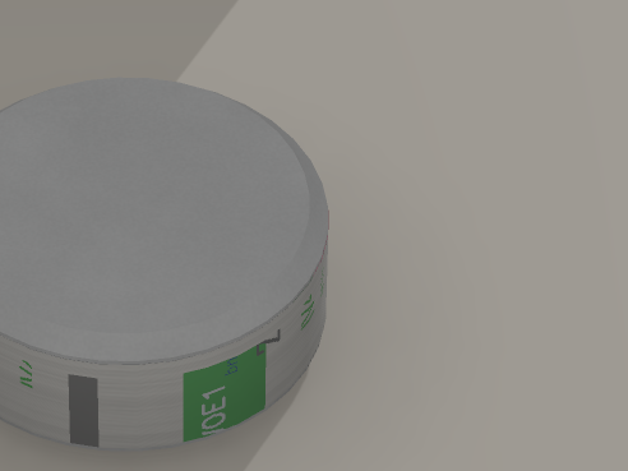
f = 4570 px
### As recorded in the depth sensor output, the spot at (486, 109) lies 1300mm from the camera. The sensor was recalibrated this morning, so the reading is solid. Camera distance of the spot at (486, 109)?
1300mm

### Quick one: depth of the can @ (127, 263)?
About 1190mm

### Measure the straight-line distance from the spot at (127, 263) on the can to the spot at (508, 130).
About 151mm

